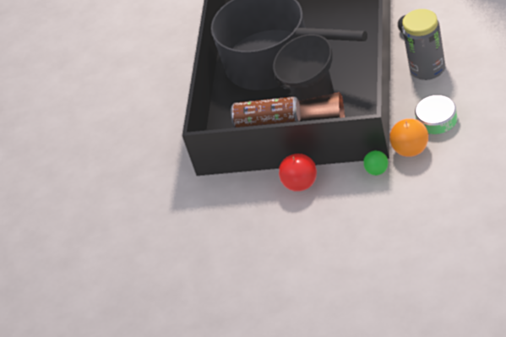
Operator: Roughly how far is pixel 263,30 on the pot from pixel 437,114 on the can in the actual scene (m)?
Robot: About 0.52 meters.
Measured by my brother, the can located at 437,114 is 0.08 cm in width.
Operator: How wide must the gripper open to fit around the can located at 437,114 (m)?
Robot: 0.08 cm can't be right. It looks like about 0.08 meters.
